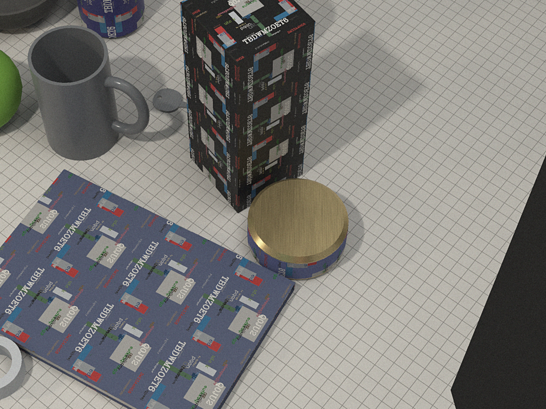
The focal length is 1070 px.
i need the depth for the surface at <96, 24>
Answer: 102.7 cm
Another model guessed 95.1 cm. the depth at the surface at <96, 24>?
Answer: 102.7 cm
